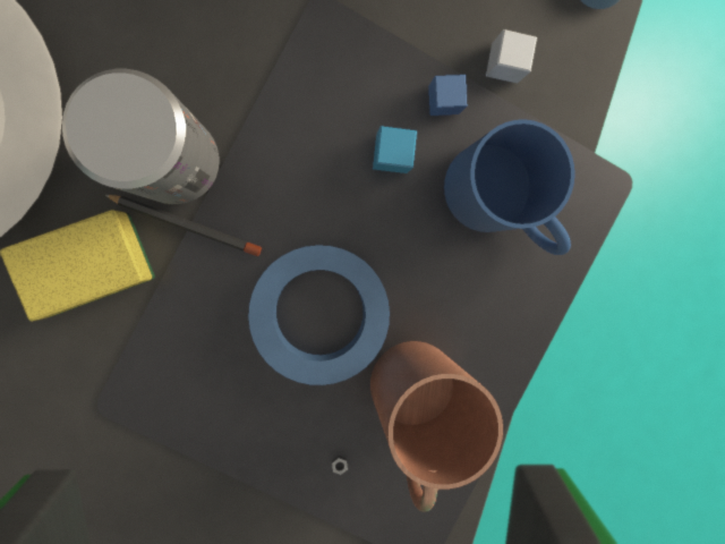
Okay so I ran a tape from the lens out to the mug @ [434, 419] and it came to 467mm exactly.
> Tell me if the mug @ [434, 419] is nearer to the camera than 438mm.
no
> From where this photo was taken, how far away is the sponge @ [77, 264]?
410mm
